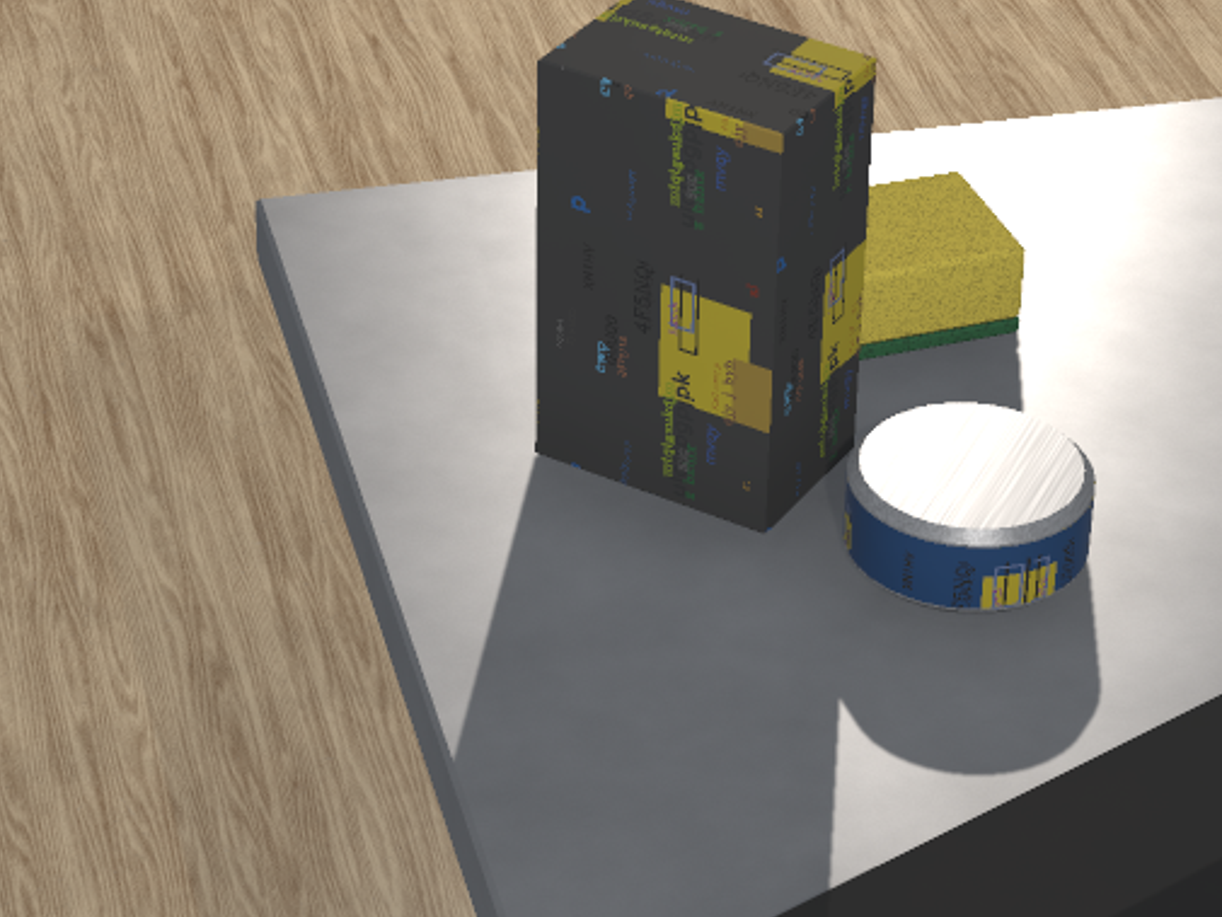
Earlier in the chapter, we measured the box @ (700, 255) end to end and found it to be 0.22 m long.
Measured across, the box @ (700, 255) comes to 0.14 m.
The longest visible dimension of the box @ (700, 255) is 0.22 m.
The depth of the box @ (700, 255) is 1.68 m.
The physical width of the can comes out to 0.1 m.
